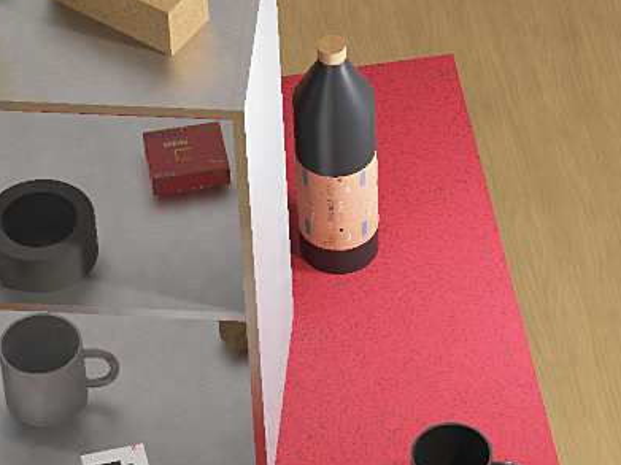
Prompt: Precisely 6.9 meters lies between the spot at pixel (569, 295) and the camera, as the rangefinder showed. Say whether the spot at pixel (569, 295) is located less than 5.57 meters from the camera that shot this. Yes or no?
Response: No

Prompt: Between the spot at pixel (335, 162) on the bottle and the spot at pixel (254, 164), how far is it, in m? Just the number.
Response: 0.54

